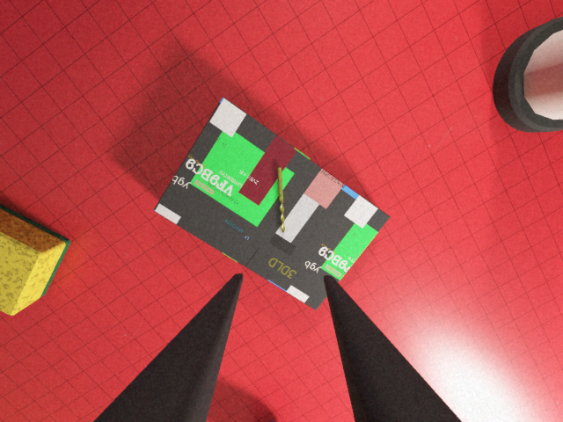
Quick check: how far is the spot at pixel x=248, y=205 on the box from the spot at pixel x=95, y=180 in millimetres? 145 millimetres
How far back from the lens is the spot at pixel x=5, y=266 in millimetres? 235 millimetres
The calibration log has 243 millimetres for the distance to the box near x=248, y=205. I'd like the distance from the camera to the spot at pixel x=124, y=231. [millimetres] 270 millimetres
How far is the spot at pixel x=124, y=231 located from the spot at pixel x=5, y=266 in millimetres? 92 millimetres
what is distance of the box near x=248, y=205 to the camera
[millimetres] 243 millimetres
